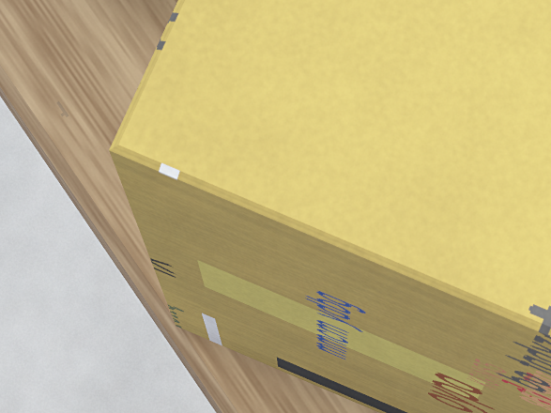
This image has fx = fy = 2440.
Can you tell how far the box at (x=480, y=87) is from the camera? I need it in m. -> 0.26
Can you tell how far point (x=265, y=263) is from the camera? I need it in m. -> 0.287
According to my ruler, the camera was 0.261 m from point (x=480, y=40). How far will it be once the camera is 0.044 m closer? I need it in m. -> 0.217
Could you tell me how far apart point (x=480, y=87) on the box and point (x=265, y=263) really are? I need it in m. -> 0.041
